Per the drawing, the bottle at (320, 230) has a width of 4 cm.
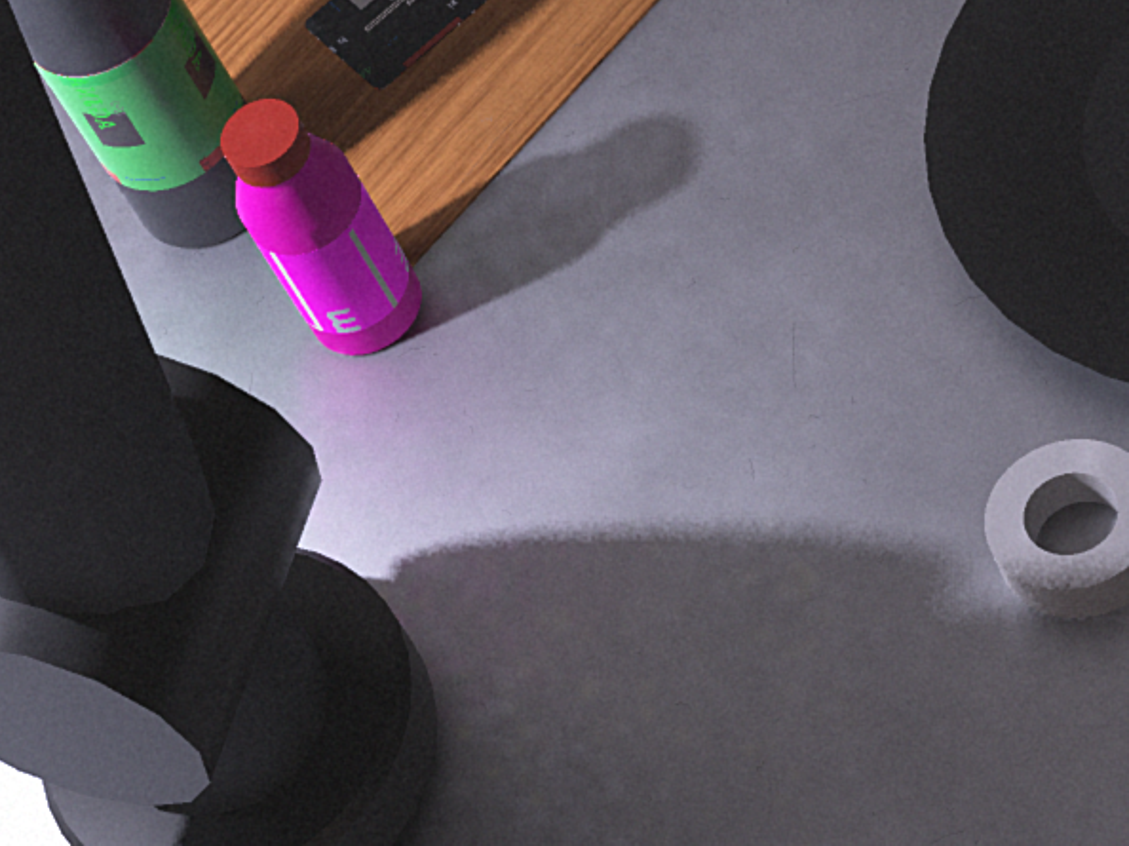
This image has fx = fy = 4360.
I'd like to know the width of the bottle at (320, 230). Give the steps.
Actual size = 4.0 cm (your figure)
There's nothing to calculate: the width is 4.0 cm.
